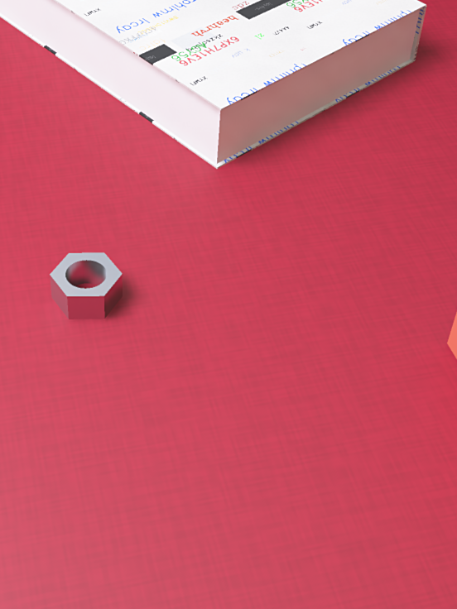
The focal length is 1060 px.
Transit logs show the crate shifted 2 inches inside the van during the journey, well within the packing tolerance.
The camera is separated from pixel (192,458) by 15.3 inches.
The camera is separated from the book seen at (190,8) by 21.5 inches.
